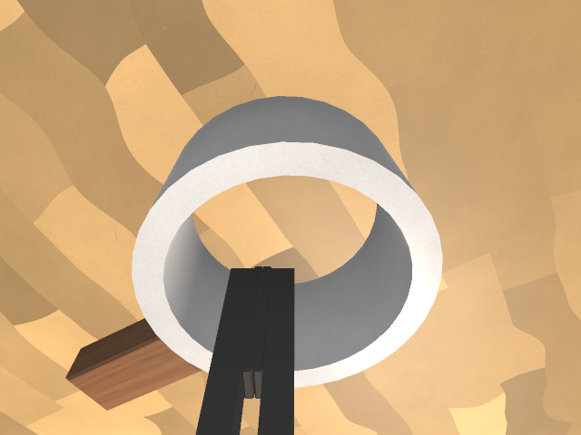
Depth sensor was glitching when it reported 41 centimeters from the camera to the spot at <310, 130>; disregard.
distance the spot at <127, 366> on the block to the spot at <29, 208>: 8 centimeters.
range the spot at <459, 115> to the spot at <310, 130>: 7 centimeters.
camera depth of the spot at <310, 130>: 11 centimeters.
